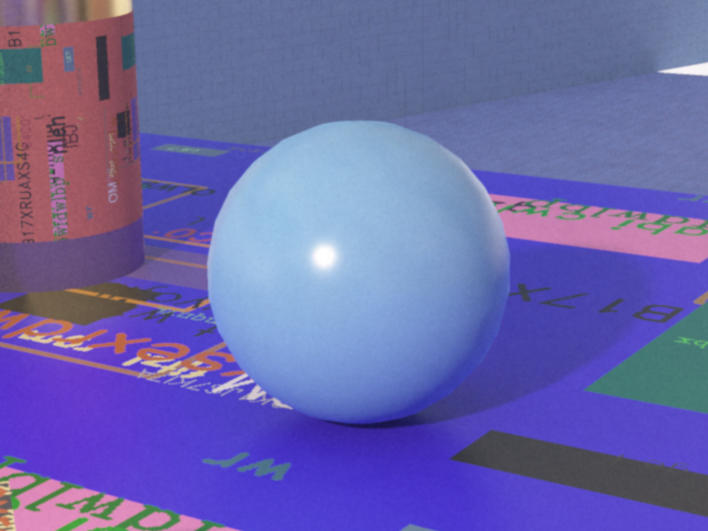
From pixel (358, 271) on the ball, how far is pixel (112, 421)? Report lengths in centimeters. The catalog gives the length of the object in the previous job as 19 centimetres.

7.6 centimetres

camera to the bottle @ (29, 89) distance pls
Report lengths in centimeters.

44.6 centimetres

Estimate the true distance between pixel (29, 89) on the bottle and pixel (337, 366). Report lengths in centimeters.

16.2 centimetres

